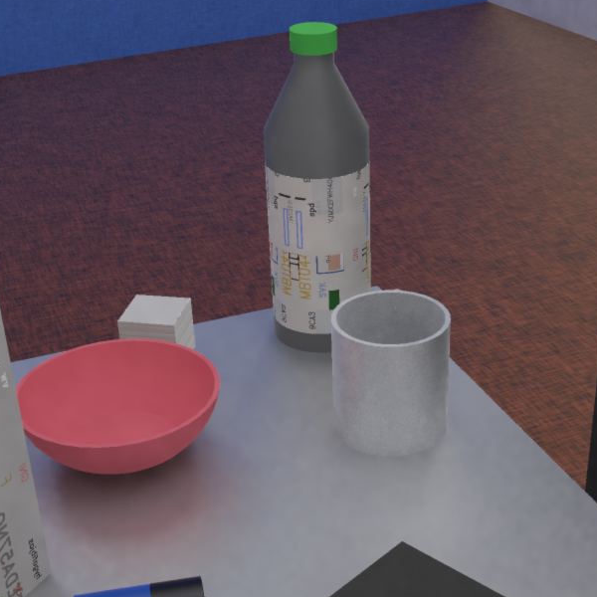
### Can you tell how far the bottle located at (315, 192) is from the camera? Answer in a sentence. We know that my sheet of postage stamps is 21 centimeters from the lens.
The distance between the lens and the bottle located at (315, 192) is 75.8 centimeters.

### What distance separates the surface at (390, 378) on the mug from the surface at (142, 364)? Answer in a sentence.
The straight-line distance between the surface at (390, 378) on the mug and the surface at (142, 364) is 17.4 centimeters.

